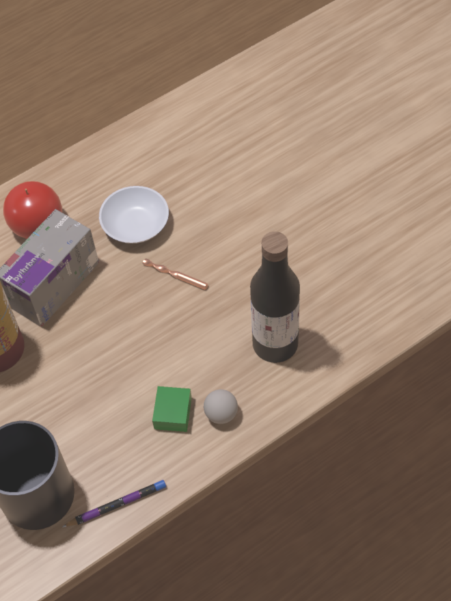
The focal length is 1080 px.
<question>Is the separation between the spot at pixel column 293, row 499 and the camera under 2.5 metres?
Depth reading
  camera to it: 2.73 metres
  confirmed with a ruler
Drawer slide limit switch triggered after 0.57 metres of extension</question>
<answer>No</answer>
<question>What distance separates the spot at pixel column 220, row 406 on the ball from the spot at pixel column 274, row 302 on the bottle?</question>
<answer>About 0.2 metres</answer>
